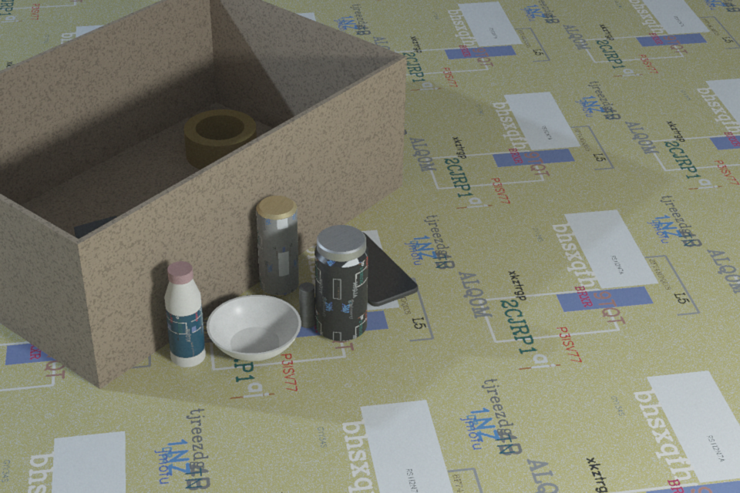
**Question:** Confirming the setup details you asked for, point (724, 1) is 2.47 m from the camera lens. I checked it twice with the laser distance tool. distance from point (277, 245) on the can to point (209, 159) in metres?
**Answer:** 0.34 m

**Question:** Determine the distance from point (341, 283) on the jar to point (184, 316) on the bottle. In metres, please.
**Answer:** 0.2 m

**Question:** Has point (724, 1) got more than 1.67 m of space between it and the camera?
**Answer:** yes

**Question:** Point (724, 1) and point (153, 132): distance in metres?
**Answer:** 1.17 m

